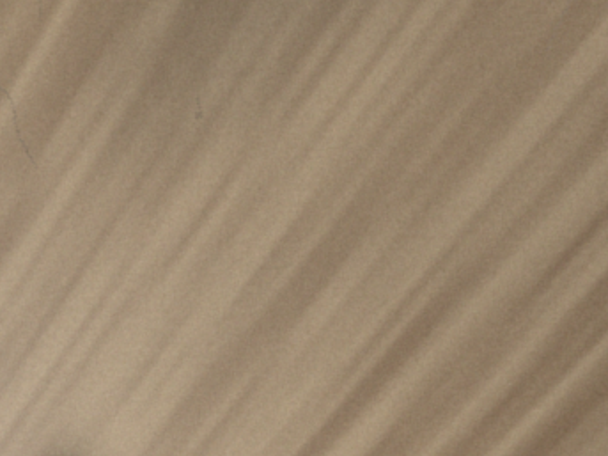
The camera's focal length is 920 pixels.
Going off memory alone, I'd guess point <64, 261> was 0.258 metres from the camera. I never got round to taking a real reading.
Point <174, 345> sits 0.135 metres from the camera.
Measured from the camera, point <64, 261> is 0.132 metres away.
